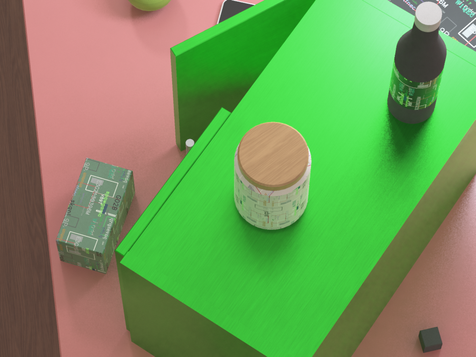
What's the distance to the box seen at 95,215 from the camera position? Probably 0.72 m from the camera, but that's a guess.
2.59 m
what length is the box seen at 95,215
0.14 m
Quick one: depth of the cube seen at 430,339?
2.58 m
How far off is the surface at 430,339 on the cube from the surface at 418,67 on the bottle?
0.46 m
